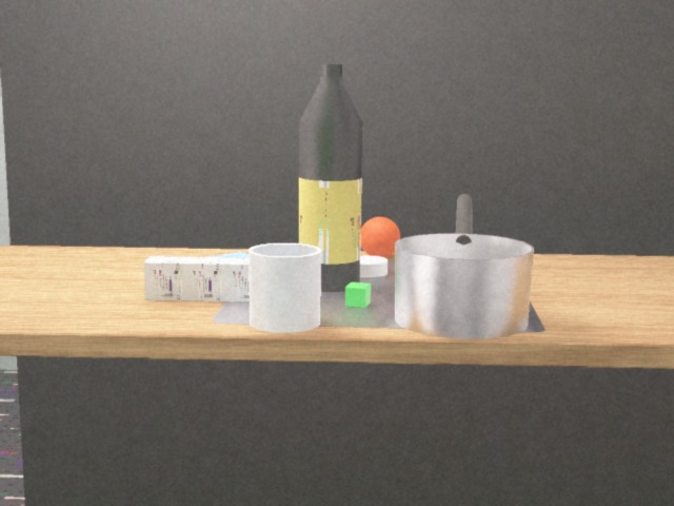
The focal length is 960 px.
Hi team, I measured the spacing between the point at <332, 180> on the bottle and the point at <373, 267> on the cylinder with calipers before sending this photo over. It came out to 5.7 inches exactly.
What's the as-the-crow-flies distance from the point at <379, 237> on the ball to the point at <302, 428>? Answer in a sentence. Measured point to point, the point at <379, 237> on the ball and the point at <302, 428> are 19.3 inches apart.
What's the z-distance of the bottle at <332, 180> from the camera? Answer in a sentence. The bottle at <332, 180> is at a depth of 41.9 inches.
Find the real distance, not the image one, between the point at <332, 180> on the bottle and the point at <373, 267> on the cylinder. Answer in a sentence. Between the point at <332, 180> on the bottle and the point at <373, 267> on the cylinder, the distance is 5.7 inches.
